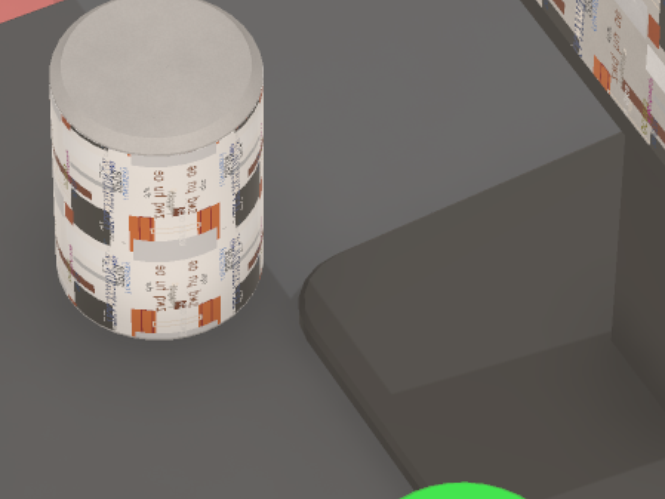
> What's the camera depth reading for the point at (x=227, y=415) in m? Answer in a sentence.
The depth of the point at (x=227, y=415) is 2.25 meters.
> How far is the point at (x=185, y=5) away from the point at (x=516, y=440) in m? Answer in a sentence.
The direct distance between the point at (x=185, y=5) and the point at (x=516, y=440) works out to 0.19 meters.
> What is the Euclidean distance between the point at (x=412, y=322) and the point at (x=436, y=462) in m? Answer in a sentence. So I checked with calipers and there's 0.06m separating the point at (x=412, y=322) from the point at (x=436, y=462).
Measured point to point, the point at (x=412, y=322) and the point at (x=436, y=462) are 0.06 meters apart.
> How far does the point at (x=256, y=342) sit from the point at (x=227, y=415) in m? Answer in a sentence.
In the real scene, the point at (x=227, y=415) and the point at (x=256, y=342) are separated by 0.03 meters, point to point.
